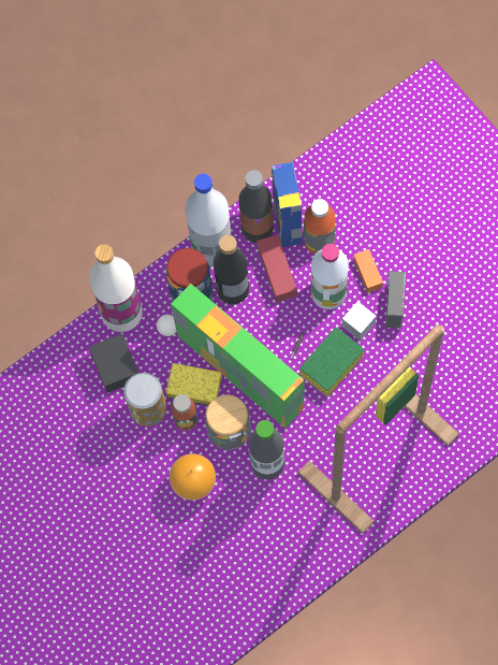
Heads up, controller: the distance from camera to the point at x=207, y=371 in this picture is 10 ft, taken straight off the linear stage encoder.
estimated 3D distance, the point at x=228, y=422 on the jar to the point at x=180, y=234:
3 ft
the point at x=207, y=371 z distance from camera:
10 ft
